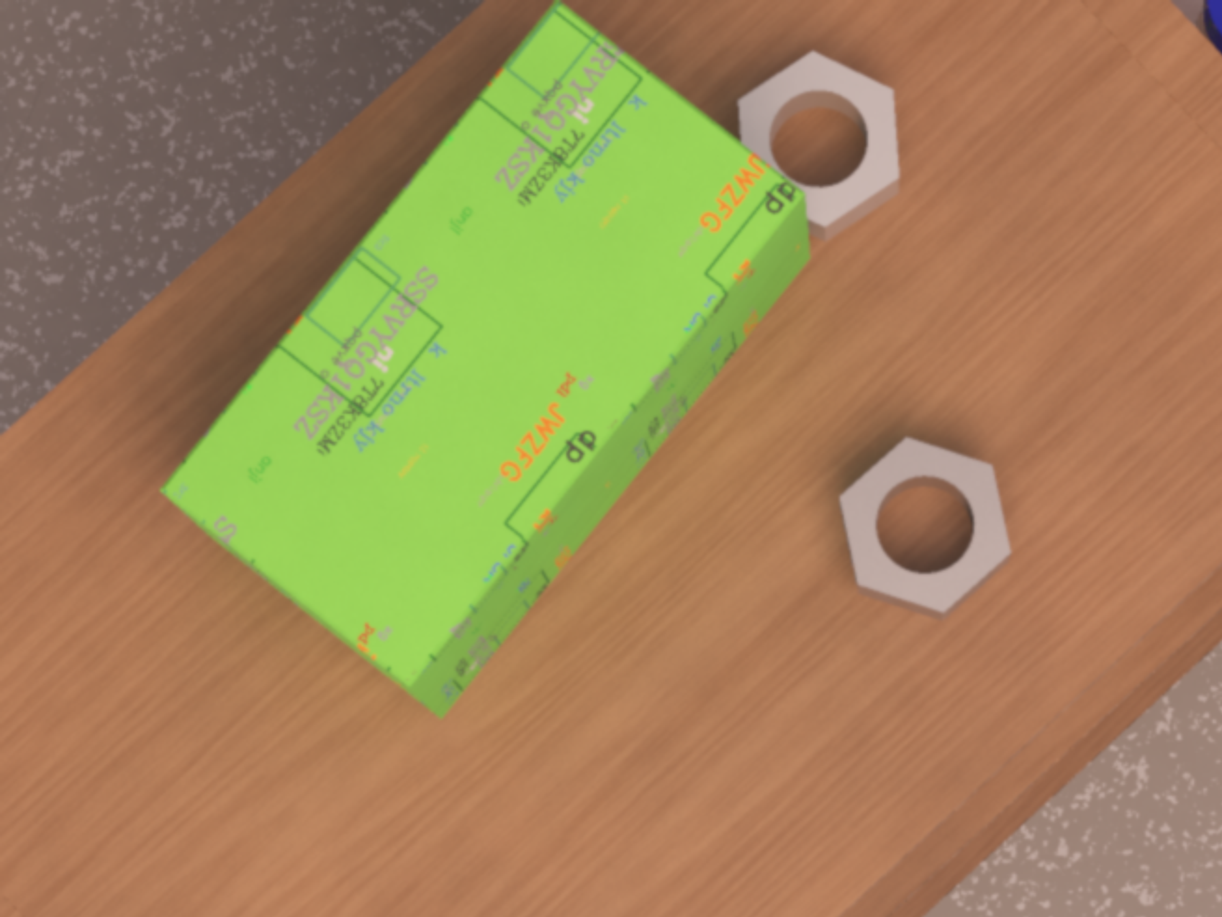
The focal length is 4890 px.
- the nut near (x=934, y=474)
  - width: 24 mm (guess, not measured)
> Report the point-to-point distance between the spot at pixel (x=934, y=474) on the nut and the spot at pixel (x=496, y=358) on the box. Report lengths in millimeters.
approximately 103 mm
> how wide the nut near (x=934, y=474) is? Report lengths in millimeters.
approximately 32 mm
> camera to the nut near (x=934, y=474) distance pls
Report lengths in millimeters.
approximately 1005 mm
